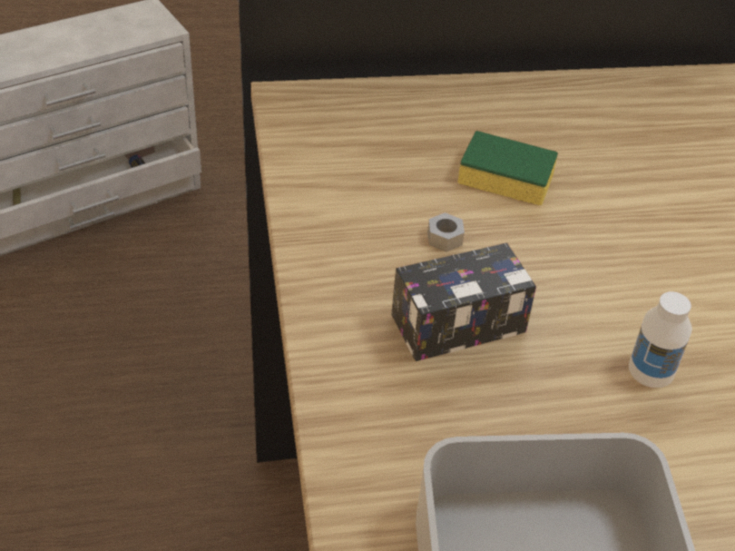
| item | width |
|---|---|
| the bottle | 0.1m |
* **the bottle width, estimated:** 0.1m
